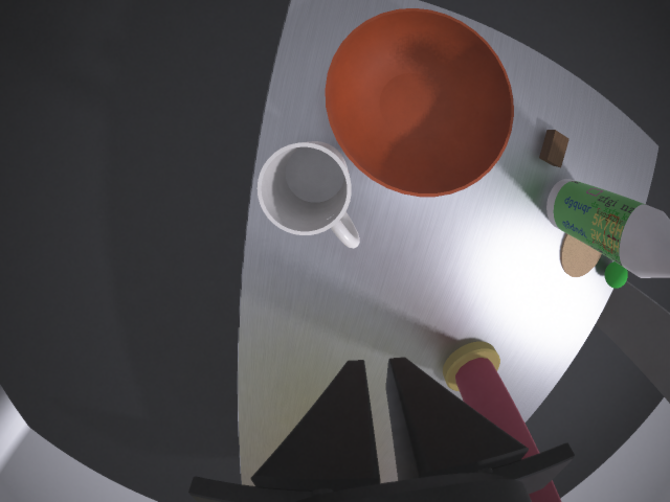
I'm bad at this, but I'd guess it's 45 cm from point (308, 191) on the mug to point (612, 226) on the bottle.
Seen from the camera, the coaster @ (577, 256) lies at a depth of 32.5 cm.
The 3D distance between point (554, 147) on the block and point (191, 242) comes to 114 cm.
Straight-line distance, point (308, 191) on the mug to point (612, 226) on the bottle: 31.6 cm.
